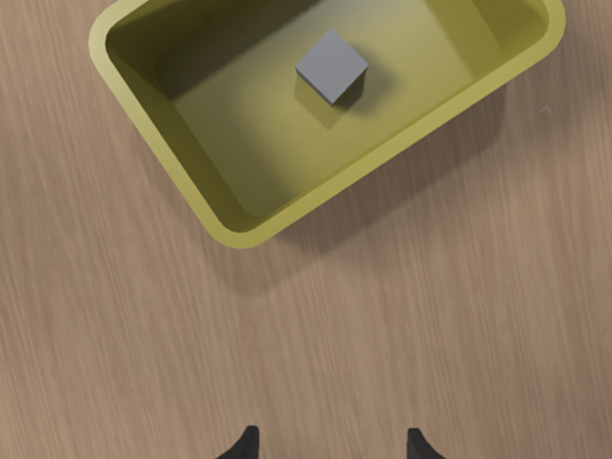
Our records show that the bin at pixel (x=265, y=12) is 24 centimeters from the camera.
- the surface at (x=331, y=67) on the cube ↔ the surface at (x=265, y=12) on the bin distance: 4 centimeters
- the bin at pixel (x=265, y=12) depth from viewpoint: 24 centimeters
